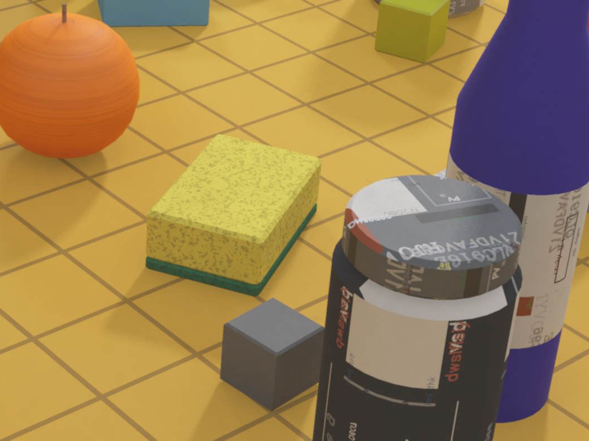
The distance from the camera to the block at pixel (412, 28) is 97.1 cm.
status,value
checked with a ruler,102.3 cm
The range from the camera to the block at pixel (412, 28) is 102.3 cm.
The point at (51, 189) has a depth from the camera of 85.3 cm.
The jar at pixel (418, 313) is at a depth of 52.8 cm.
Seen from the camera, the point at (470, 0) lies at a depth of 109.5 cm.
